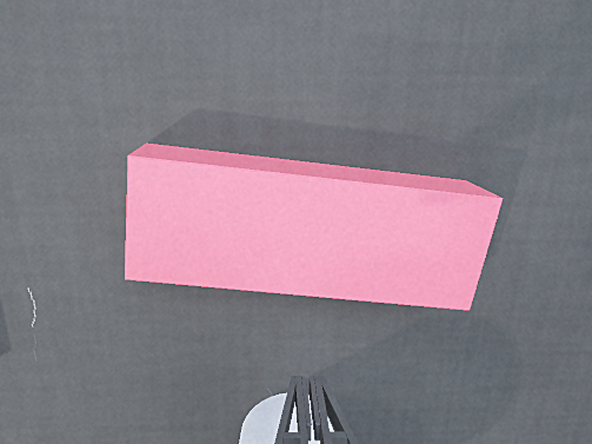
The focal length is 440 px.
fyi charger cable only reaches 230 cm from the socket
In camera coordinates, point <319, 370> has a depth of 24 cm.
